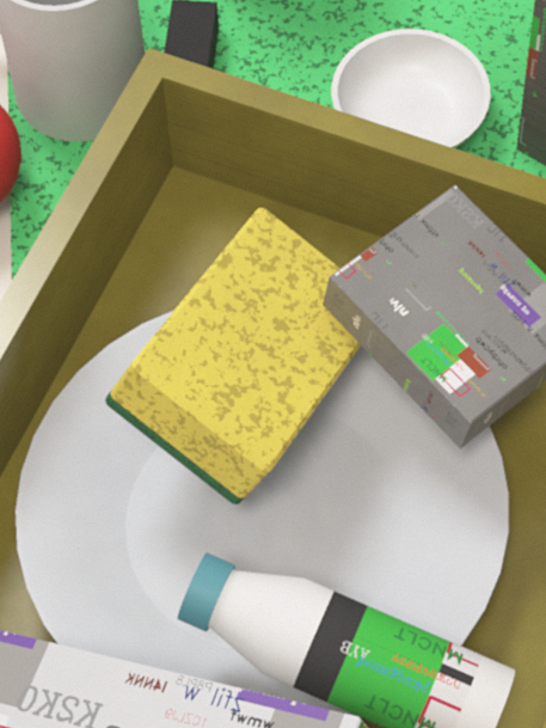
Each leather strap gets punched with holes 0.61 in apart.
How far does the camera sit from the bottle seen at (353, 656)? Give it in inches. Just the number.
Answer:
32.1
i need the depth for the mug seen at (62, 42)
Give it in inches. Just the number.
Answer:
38.1
